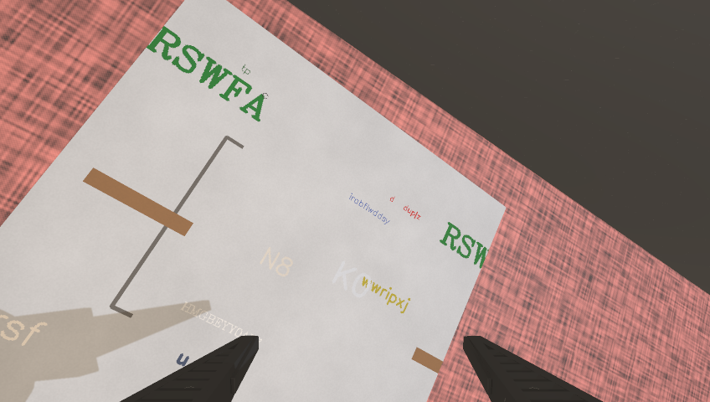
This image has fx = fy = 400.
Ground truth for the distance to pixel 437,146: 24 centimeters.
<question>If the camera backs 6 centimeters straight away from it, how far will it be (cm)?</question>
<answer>30 centimeters</answer>
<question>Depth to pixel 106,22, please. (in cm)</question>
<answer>17.9 centimeters</answer>
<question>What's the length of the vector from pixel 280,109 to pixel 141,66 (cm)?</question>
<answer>6.5 centimeters</answer>
